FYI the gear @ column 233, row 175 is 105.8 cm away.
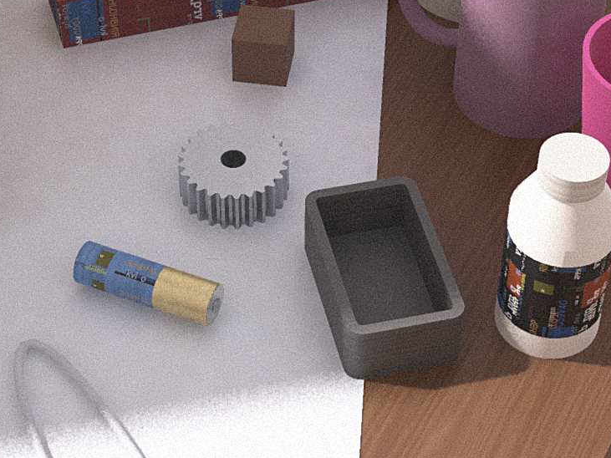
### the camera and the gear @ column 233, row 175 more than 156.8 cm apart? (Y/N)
N

